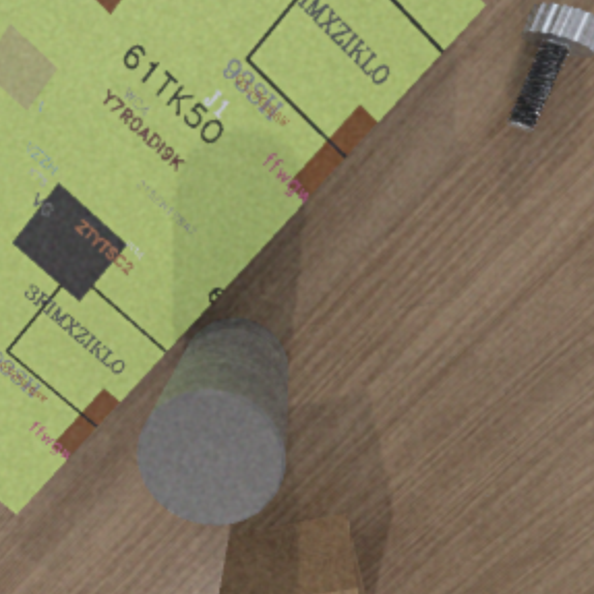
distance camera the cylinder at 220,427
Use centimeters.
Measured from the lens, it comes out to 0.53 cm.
That 0.53 cm doesn't fit this picture. I'd estimate 14.8 cm.
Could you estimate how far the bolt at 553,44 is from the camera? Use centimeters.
About 18.8 cm
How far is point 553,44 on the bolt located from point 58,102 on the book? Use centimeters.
About 12.8 cm
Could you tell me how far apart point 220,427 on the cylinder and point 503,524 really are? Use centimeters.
About 12.8 cm
